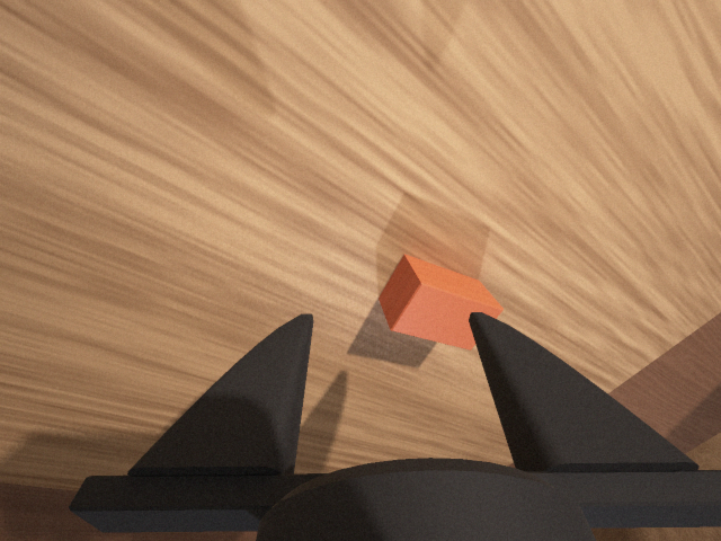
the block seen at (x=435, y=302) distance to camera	5.6 inches
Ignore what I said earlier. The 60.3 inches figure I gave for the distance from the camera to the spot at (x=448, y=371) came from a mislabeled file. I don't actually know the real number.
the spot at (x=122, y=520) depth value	2.5 inches
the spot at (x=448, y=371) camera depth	8.3 inches
